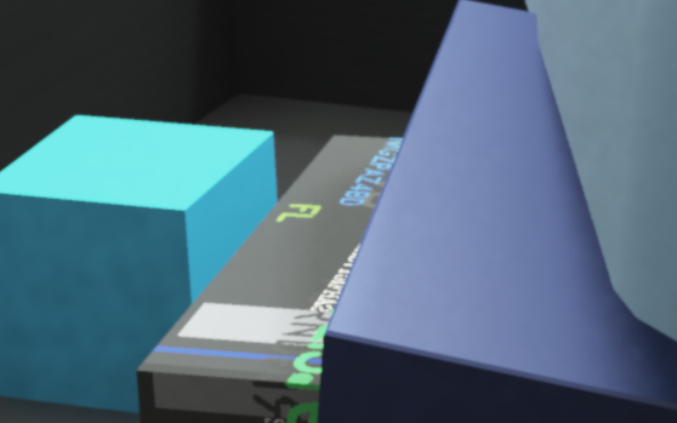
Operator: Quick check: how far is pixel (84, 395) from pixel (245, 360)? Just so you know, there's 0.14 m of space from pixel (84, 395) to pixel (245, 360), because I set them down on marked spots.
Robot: 0.14 m.
